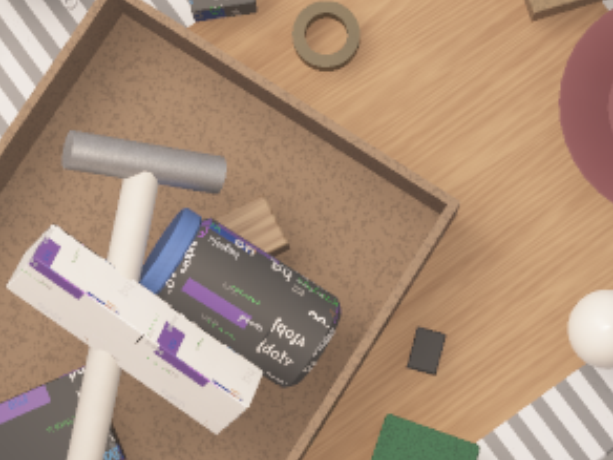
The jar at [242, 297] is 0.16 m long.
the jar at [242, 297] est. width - 0.08 m.
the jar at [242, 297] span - 0.16 m.
